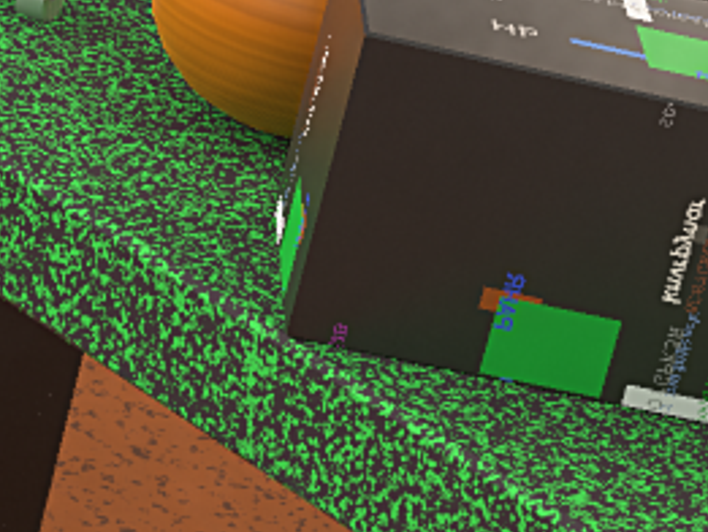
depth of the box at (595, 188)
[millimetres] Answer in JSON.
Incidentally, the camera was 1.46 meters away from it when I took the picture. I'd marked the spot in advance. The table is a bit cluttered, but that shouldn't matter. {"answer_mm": 1460}
